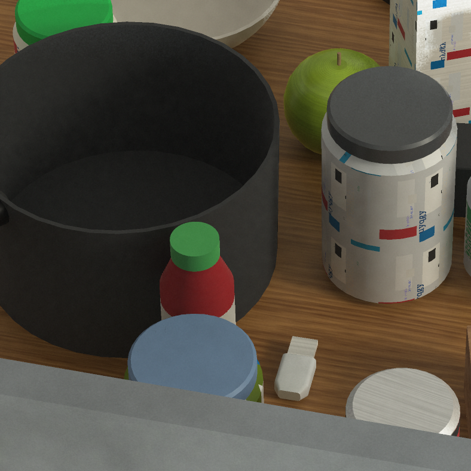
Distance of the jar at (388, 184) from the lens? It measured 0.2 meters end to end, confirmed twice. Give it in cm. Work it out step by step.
Real size = 20.0 cm, as given
Edge pixels: (389, 66), (389, 303)
Apparent size = 303 - 66 = 237 px
Focal length: about 2780 px
Distance = focal length * real size / apparent size = 2780 * 20.0 / 237 = 234.6 cm
